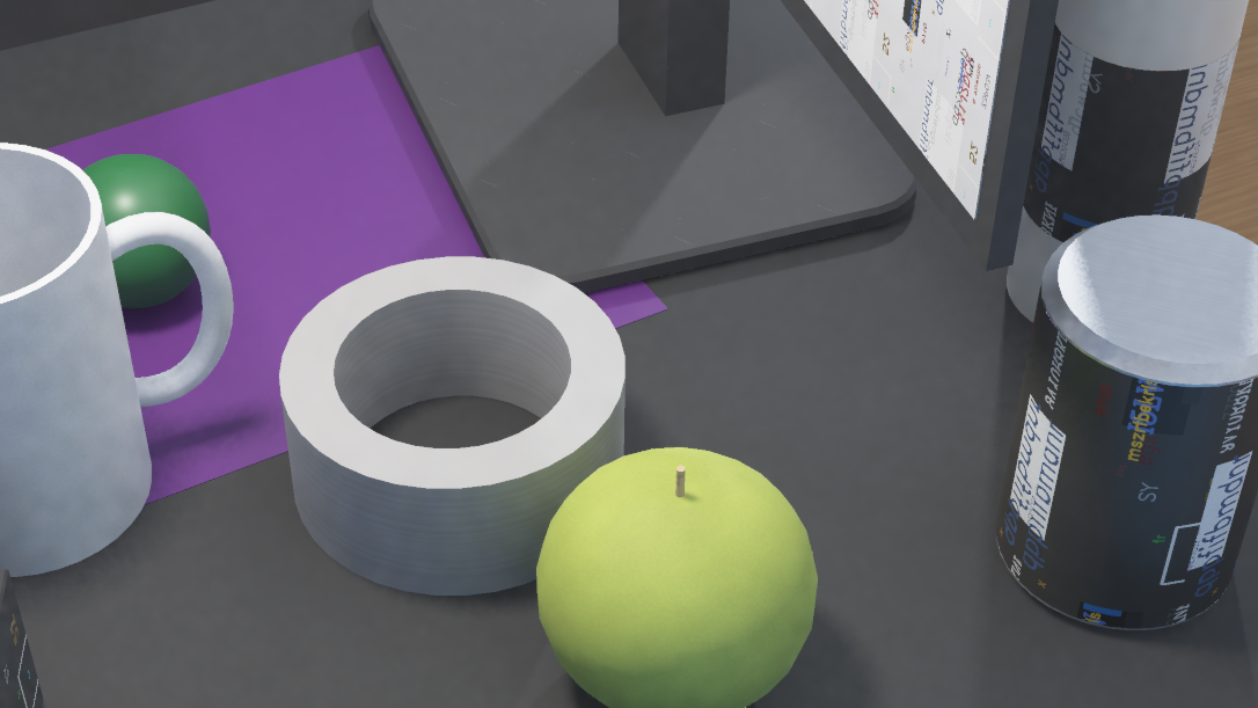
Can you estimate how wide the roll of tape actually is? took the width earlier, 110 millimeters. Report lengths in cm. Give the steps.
True span: about 11.0 cm (your figure)
There's nothing to calculate: the width is 11.0 cm.
